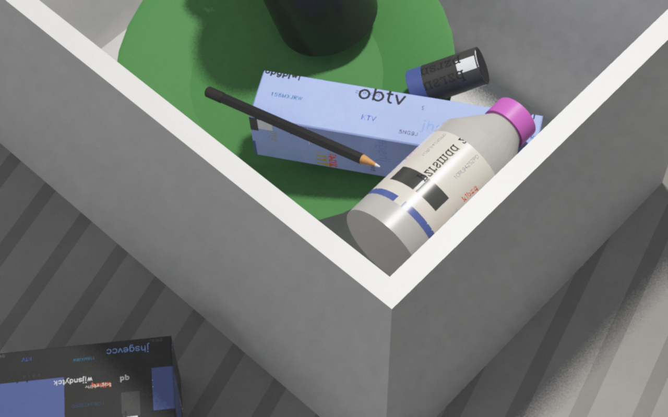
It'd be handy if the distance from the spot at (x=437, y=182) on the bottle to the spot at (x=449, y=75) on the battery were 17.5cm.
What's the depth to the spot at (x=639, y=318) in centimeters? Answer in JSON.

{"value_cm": 99.3}

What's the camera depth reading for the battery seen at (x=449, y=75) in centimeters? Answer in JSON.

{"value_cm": 95.8}

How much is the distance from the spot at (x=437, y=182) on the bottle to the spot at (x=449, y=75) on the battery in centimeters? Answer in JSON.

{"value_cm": 13.2}

